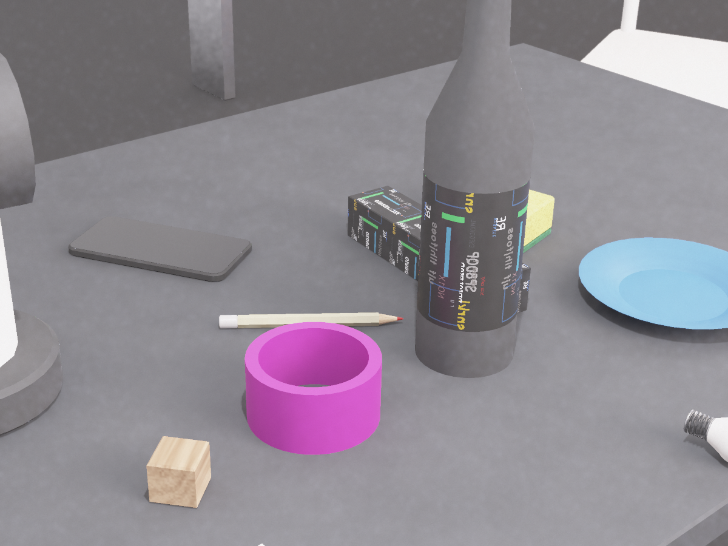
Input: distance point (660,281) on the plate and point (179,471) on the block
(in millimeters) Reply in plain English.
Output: approx 479 millimetres
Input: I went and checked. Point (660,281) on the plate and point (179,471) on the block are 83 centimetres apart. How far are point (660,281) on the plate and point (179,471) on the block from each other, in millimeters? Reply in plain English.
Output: I get 830 millimetres.
